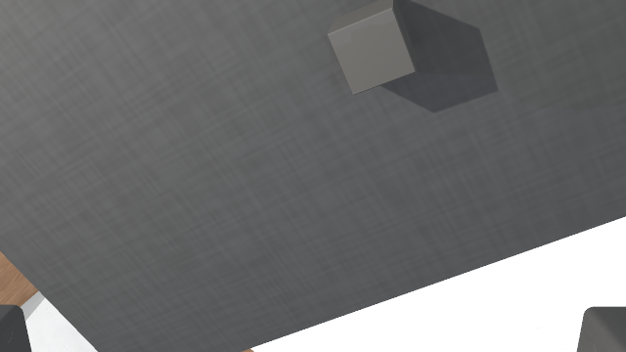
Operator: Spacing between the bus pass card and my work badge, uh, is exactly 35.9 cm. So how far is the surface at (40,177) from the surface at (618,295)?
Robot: 40.8 cm
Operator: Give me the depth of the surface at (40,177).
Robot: 38.8 cm
